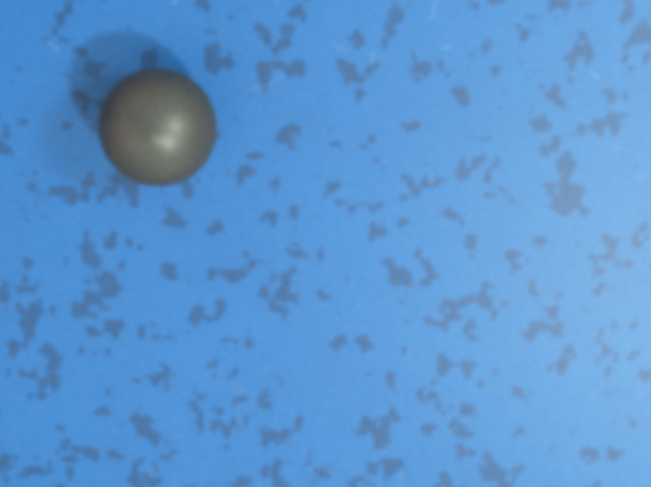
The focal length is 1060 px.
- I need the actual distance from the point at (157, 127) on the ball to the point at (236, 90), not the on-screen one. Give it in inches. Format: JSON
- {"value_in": 1.9}
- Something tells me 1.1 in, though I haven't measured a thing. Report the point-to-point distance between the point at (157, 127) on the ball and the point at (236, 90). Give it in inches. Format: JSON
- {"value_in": 1.9}
